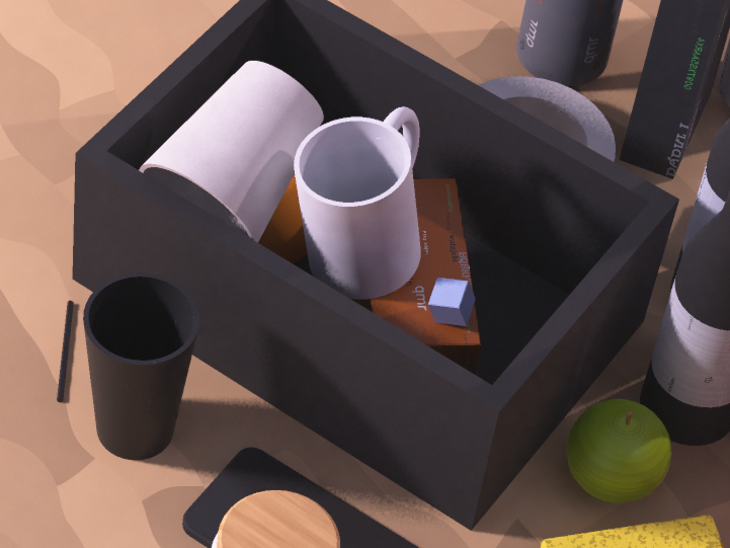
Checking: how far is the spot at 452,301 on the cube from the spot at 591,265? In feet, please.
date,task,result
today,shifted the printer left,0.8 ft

about 0.5 ft

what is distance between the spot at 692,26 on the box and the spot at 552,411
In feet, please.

about 0.9 ft

